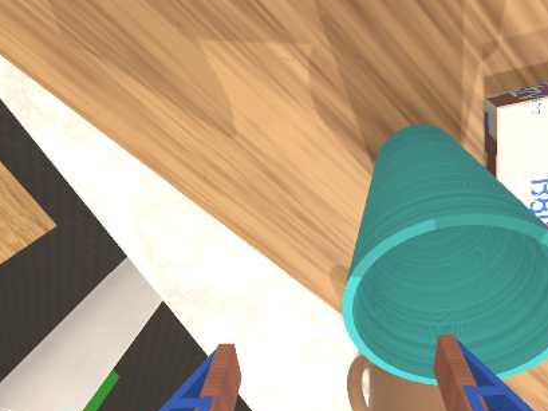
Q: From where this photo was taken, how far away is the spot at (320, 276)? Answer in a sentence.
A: The distance between the lens and the spot at (320, 276) is 23.3 centimeters.
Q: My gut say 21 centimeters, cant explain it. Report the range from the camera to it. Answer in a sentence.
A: The camera sees the spot at (320, 276) at a depth of 23.3 centimeters.
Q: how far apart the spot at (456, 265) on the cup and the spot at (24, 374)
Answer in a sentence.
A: The Euclidean distance from the spot at (456, 265) on the cup to the spot at (24, 374) measures 48 centimeters.
